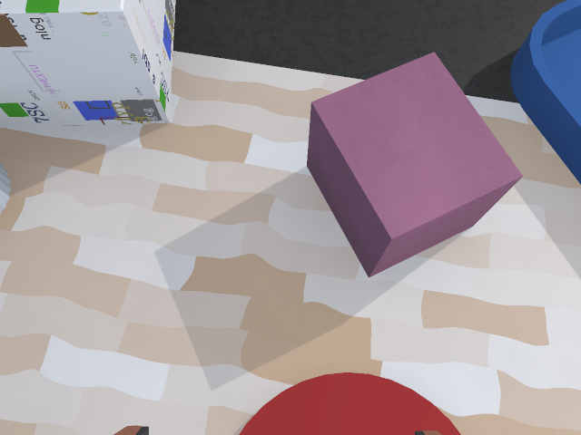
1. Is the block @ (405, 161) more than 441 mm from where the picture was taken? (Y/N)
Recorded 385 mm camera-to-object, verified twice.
N
